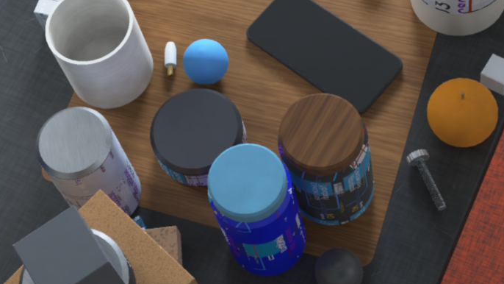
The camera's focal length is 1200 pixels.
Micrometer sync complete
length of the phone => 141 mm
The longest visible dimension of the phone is 141 mm.
